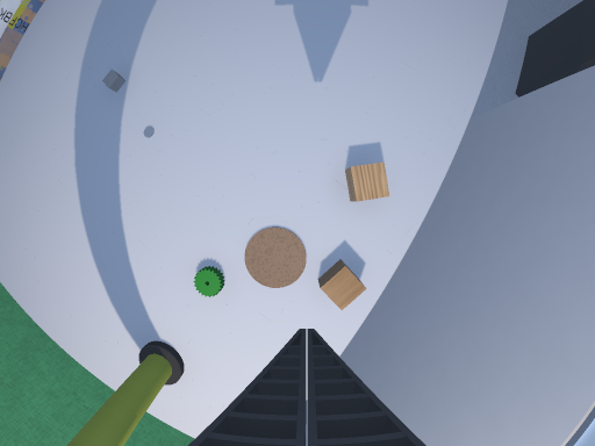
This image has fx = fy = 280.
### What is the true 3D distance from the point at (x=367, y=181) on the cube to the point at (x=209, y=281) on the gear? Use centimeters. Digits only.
27.6

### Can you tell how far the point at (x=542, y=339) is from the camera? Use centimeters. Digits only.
36.1

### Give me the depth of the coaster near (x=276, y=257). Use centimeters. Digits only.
43

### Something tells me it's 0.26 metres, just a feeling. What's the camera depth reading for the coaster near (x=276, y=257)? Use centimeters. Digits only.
43

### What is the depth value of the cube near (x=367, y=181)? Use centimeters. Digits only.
37.6

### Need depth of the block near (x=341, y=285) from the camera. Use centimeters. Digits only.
38.9

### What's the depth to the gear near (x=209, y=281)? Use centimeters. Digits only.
41.5

